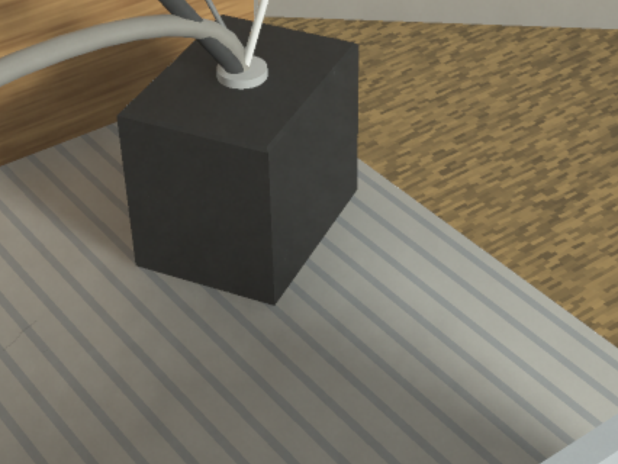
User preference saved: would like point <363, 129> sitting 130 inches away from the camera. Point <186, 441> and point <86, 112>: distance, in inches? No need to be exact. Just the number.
11
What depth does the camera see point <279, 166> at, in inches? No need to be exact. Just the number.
26
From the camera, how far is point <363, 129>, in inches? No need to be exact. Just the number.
99
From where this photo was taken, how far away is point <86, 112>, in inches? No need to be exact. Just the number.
33
